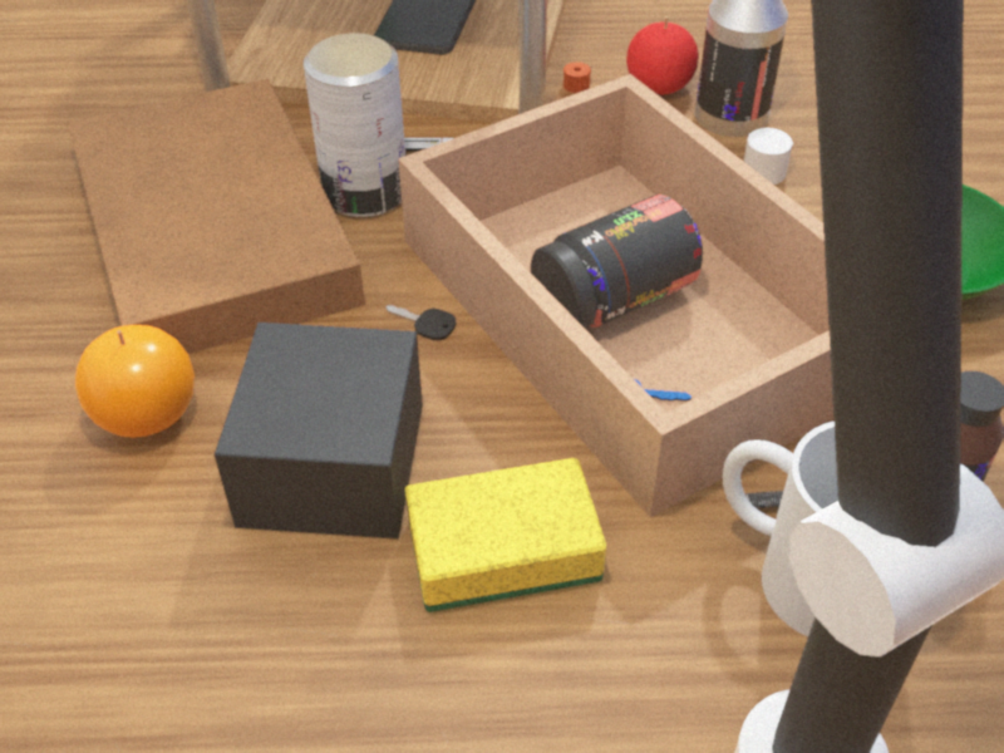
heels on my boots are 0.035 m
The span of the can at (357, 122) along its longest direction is 0.13 m.
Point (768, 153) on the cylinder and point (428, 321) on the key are 0.3 m apart.
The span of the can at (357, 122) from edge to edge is 0.06 m.
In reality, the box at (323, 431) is 0.12 m wide.
